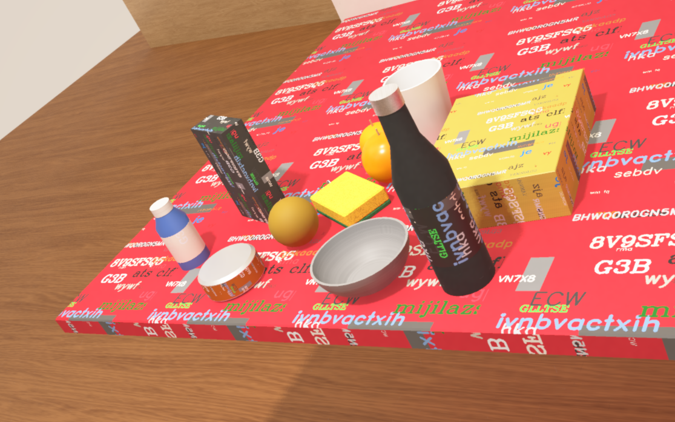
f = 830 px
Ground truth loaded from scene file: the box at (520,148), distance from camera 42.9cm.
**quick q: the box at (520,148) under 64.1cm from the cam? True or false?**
True.

